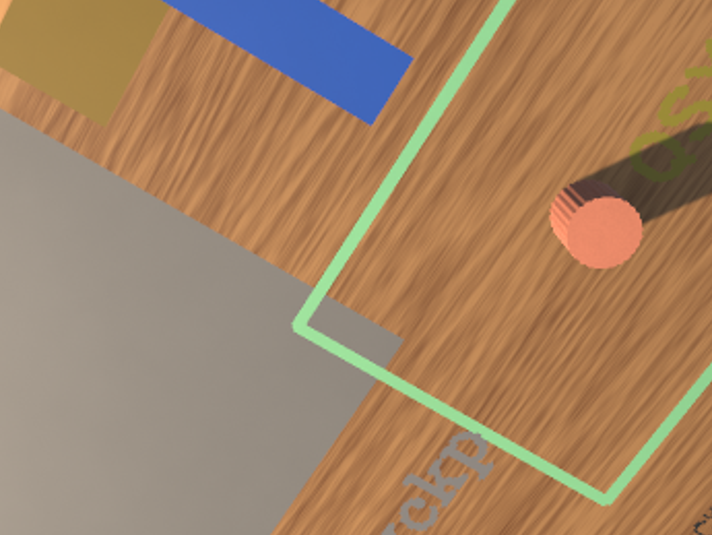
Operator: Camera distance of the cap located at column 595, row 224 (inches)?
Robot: 10.9 inches.
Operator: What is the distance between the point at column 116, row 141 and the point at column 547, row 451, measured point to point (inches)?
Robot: 6.6 inches.
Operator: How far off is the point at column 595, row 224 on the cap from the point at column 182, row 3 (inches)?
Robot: 5.1 inches.
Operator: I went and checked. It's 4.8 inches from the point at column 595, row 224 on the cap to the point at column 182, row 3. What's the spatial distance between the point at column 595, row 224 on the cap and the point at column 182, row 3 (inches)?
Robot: 4.8 inches.
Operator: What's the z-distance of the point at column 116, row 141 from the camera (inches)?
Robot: 10.5 inches.
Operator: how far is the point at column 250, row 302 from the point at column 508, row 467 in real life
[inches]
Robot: 3.7 inches.
